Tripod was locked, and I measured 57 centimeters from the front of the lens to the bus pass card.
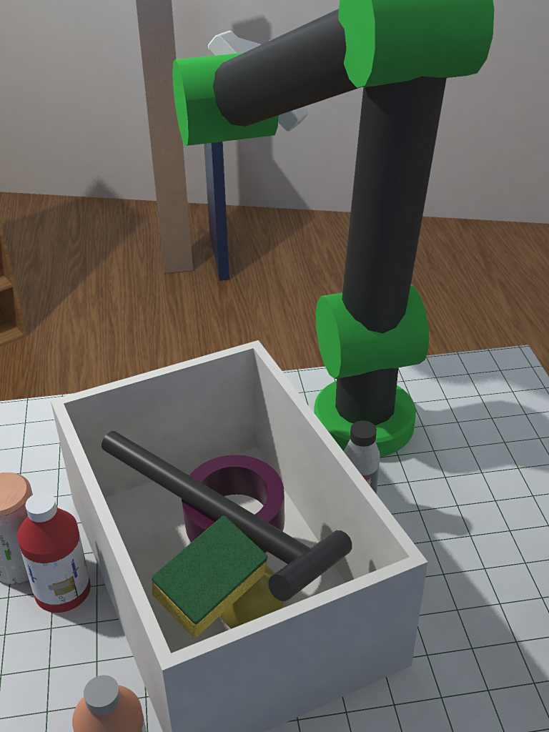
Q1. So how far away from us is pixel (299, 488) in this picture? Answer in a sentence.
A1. The camera is 105 centimeters from pixel (299, 488).

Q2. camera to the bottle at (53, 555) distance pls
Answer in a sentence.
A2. The depth is 91 centimeters.

